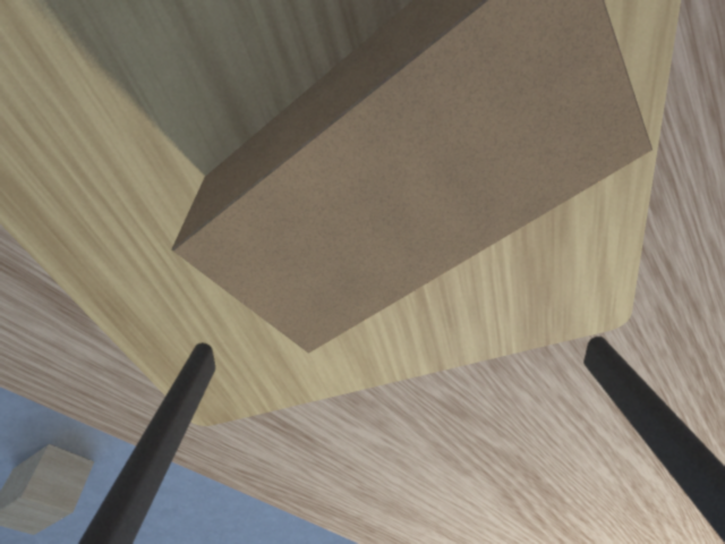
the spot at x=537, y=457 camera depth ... 42.2 cm.
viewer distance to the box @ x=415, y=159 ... 15.2 cm.
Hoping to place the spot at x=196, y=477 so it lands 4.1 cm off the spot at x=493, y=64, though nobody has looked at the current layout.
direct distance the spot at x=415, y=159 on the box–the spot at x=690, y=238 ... 21.7 cm.
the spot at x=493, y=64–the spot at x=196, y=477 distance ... 215.3 cm.
